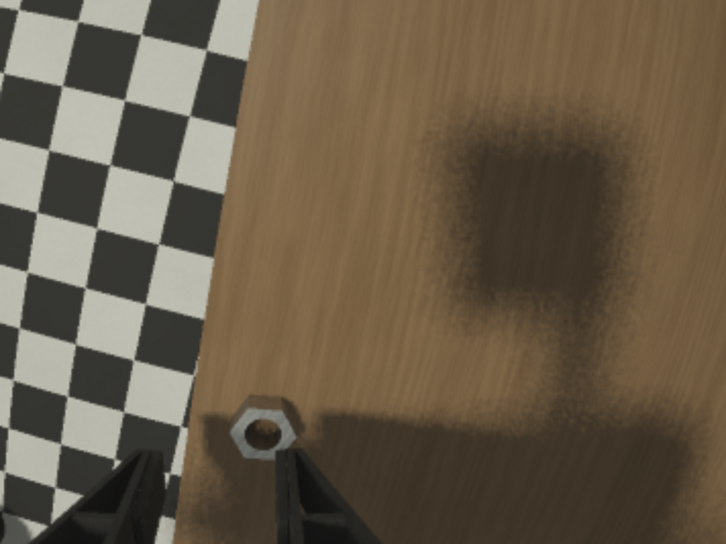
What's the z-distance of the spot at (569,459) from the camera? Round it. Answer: 6 in.
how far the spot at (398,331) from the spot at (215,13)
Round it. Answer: 3 in.
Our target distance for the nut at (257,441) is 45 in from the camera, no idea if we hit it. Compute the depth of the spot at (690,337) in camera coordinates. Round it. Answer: 6 in.
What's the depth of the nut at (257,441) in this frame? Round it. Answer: 6 in.
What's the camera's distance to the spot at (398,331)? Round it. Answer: 6 in.
